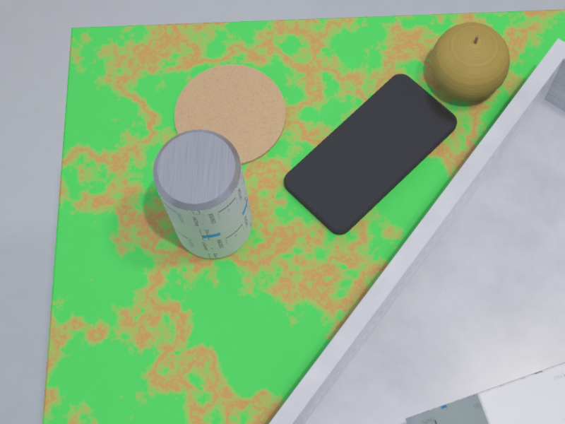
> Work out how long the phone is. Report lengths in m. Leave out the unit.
0.153
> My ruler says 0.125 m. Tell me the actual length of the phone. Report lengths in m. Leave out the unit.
0.125
